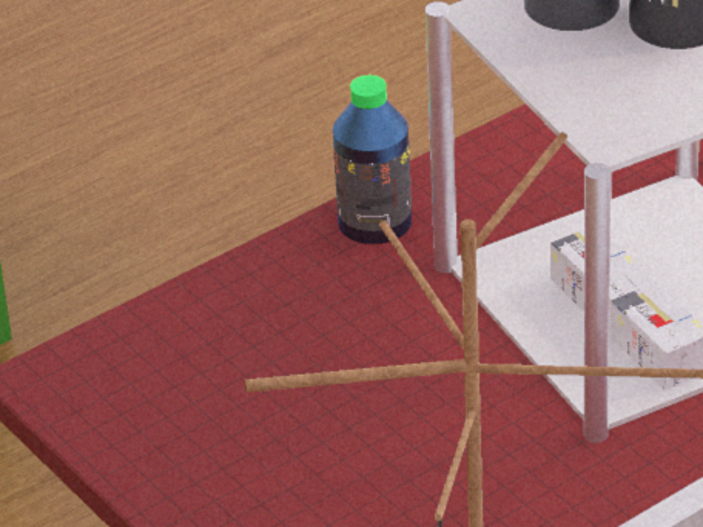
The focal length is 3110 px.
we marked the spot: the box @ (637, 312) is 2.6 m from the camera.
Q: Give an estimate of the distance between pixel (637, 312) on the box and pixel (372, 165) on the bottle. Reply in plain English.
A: The 3D distance between pixel (637, 312) on the box and pixel (372, 165) on the bottle comes to 0.28 m.
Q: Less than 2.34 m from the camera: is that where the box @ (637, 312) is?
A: No
